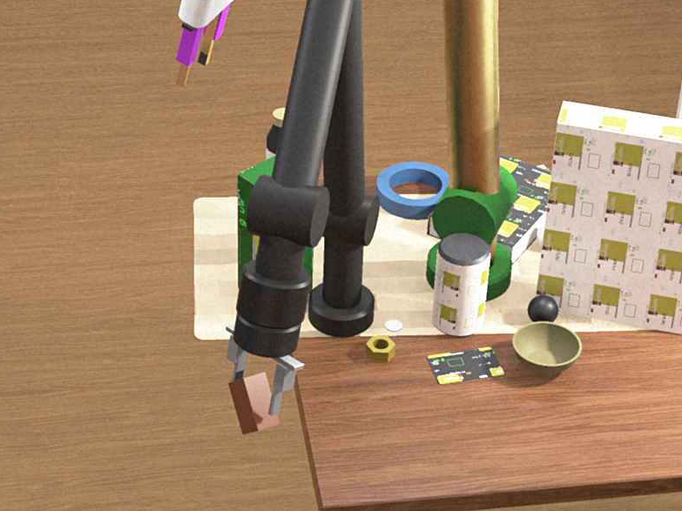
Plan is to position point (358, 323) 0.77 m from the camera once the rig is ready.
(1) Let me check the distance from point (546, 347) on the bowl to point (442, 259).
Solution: 0.18 m
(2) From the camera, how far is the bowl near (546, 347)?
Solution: 2.17 m
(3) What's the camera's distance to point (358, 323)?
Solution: 2.17 m
